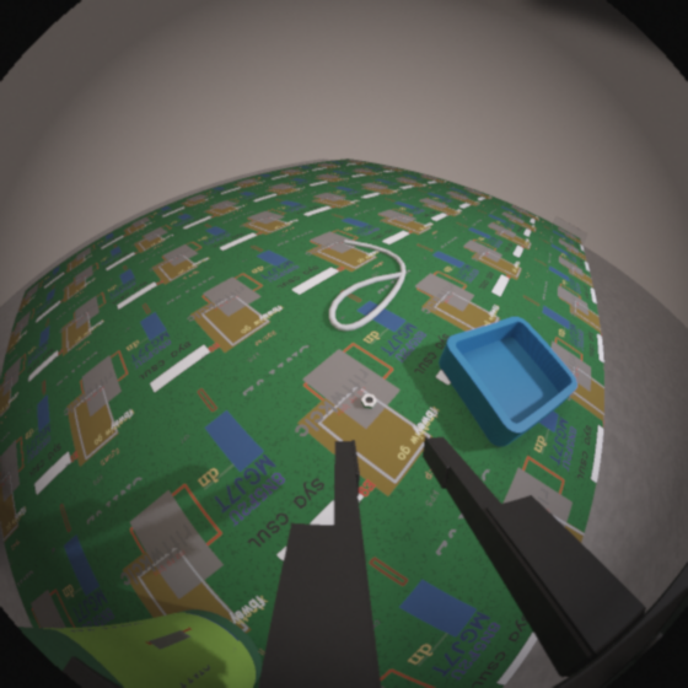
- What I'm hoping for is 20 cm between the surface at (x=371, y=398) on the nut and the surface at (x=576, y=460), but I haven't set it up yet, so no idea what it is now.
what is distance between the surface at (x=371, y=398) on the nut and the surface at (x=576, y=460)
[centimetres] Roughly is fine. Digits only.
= 19
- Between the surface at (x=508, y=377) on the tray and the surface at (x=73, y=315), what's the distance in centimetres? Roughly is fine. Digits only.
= 57
